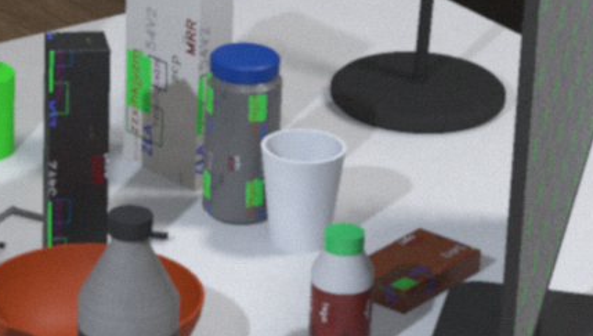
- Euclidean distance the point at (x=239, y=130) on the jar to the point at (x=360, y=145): 0.22 m.
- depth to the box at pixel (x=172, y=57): 2.7 m.
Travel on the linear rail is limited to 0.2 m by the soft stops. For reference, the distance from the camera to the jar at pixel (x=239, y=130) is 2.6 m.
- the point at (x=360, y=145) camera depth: 2.79 m.
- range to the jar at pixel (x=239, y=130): 2.6 m.
